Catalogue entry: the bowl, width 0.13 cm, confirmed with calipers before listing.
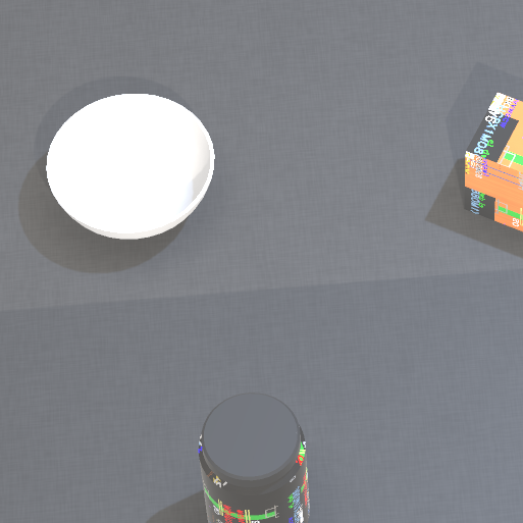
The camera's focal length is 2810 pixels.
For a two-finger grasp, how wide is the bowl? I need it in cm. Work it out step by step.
0.13 cm can't be right, so I'll go by the picture.
Distance from the camera ≈ 228.3 cm
Edges: (47, 166), (213, 166)
Span in pixels = 213 - 47 = 166 px
True span = distance from the camera · span in pixels / focal length = 228.3 · 166 / 2810 = 13.5 cm
